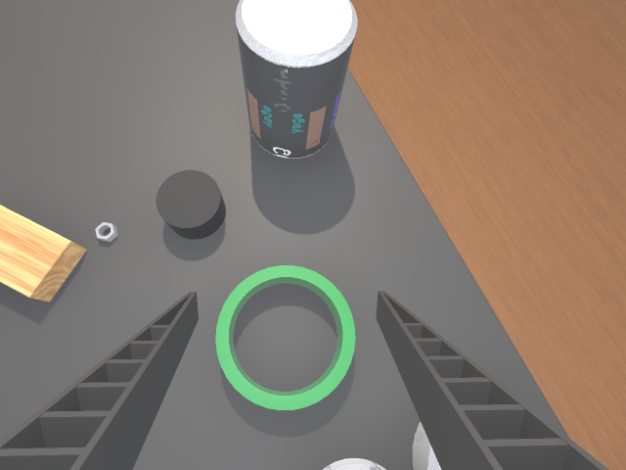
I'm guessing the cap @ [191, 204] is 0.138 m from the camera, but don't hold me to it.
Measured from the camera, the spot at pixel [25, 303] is 0.246 m away.
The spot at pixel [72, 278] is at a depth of 0.255 m.
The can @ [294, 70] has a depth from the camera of 0.204 m.
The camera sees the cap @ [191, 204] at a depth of 0.253 m.
